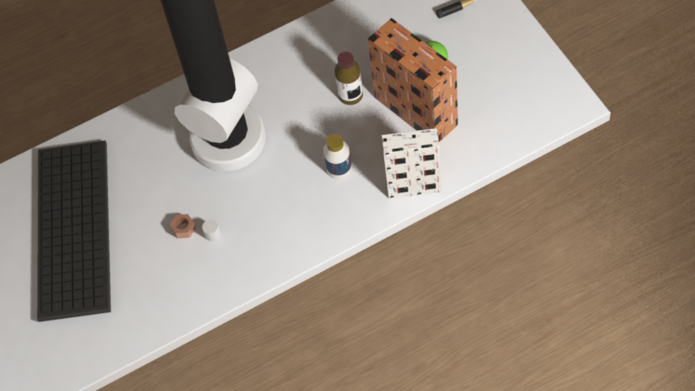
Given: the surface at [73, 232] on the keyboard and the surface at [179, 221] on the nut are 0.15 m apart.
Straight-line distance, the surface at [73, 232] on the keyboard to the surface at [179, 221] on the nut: 0.15 m.
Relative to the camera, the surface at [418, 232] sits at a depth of 2.49 m.
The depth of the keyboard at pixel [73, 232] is 1.92 m.
